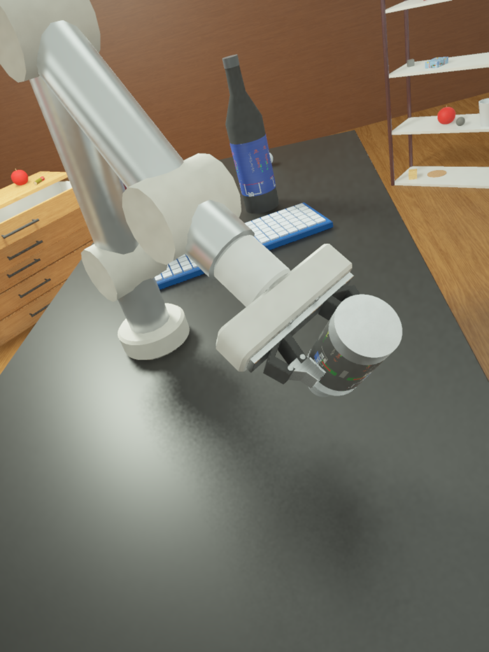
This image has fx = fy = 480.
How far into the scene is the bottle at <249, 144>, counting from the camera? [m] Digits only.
0.962

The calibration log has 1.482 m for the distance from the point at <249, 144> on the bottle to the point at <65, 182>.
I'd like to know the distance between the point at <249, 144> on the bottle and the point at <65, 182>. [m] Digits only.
1.482

